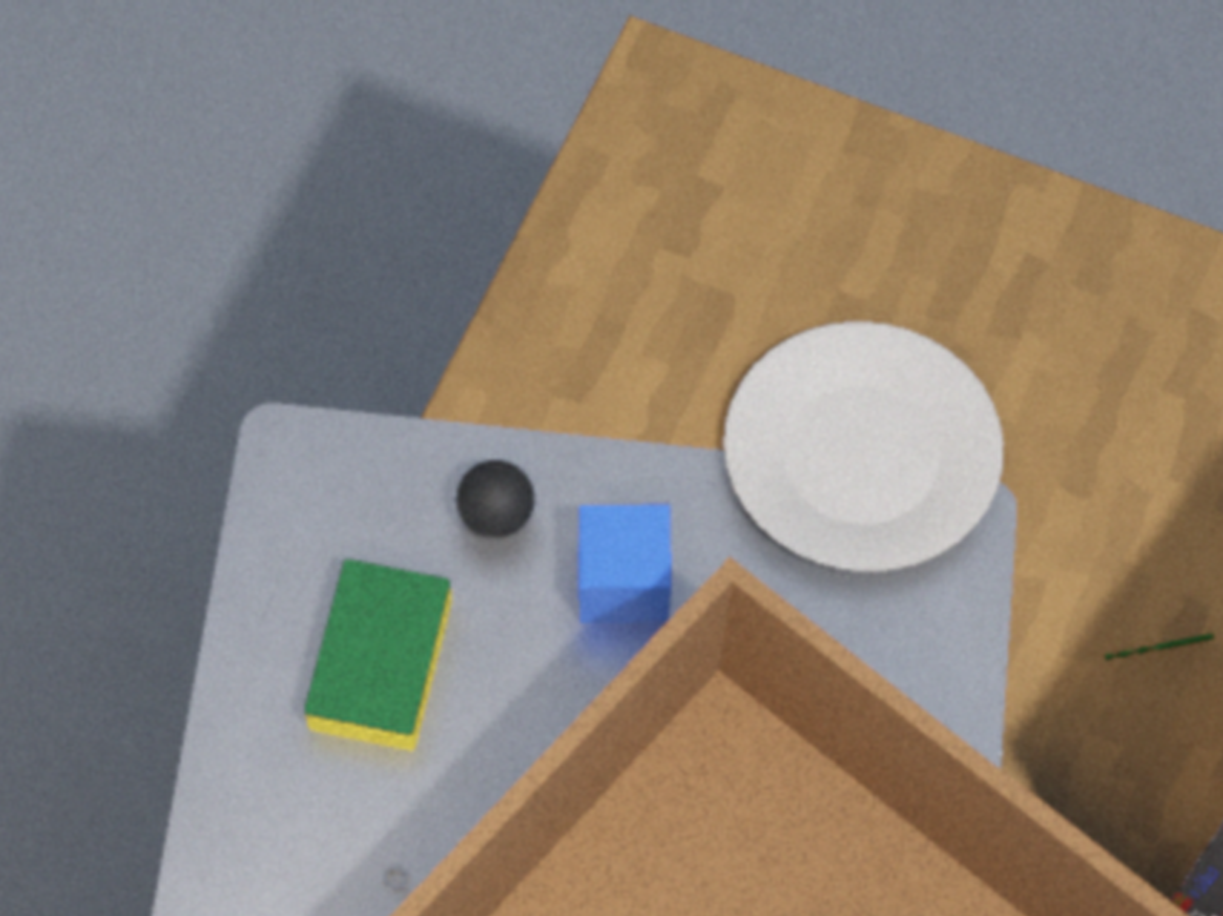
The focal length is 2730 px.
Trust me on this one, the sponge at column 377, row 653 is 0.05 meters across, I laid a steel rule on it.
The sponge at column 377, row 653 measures 0.05 meters across.
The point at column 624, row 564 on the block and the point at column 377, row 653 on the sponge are 0.11 meters apart.
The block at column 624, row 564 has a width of 0.04 meters.
